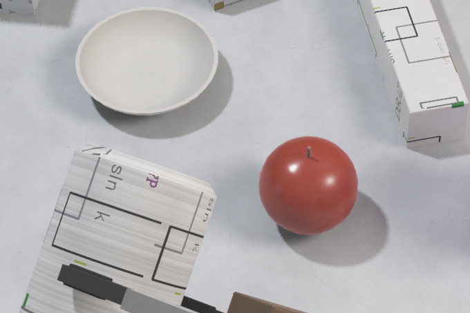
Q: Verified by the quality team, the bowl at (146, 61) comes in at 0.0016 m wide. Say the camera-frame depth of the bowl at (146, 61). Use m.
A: 1.26 m
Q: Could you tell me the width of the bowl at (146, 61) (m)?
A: Roughly 0.11 m. The 0.0016 m figure must have the wrong number or unit.
